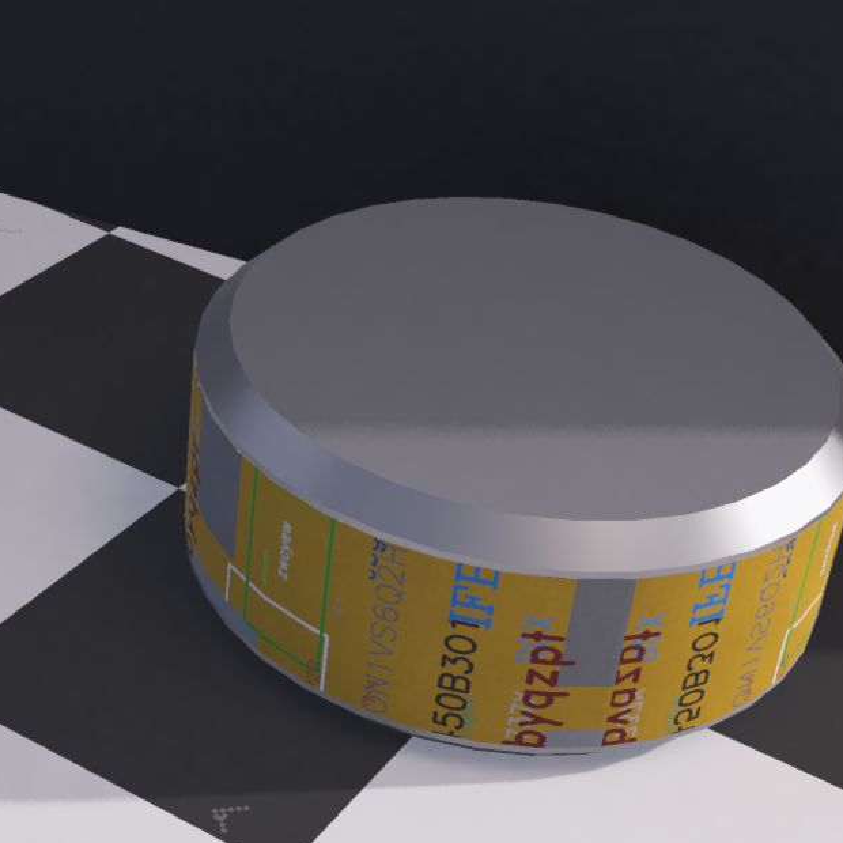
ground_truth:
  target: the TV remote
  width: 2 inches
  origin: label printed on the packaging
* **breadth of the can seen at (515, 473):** 3.2 inches.
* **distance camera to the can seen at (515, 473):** 9.2 inches.
